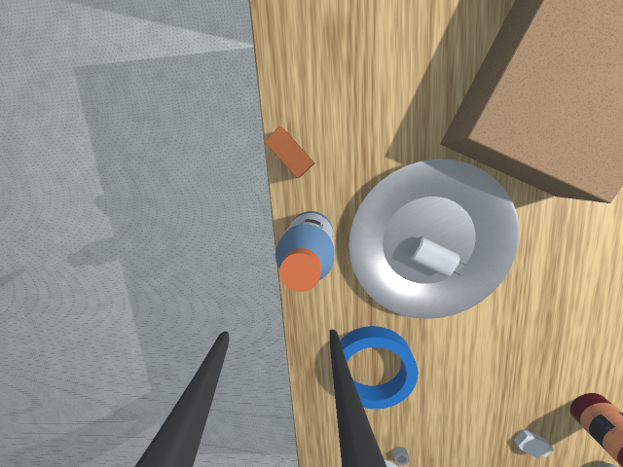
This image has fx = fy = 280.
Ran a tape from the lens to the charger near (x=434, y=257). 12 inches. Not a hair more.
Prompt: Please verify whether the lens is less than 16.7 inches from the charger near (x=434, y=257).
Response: yes

